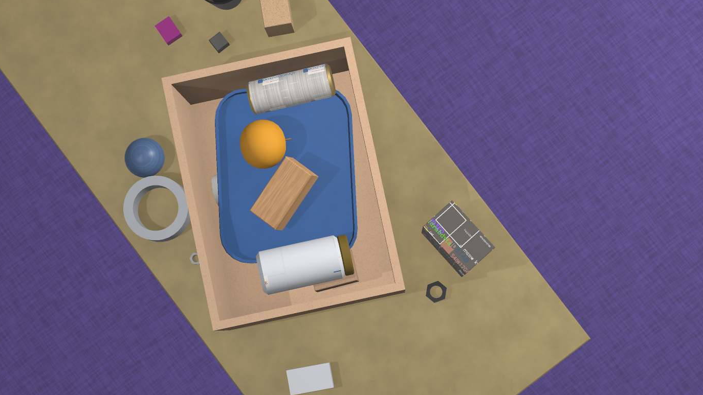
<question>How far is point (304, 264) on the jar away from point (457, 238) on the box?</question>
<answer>Approx. 0.24 meters.</answer>
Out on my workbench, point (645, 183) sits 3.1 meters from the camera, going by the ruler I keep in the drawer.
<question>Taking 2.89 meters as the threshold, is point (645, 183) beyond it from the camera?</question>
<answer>Yes.</answer>
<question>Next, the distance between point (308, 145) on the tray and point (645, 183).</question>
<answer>Approx. 1.04 meters.</answer>
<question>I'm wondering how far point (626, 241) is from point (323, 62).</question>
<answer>Approx. 1.03 meters.</answer>
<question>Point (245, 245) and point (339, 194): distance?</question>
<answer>Approx. 0.17 meters.</answer>
